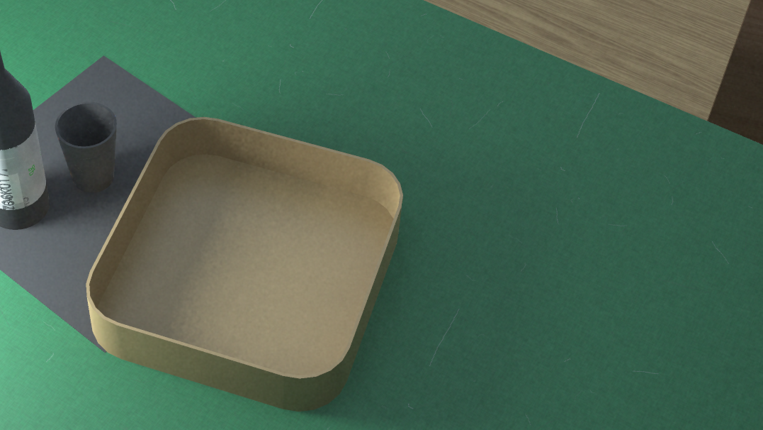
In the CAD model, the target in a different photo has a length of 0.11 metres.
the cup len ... 0.11 metres.
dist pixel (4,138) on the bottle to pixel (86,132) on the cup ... 0.18 metres.
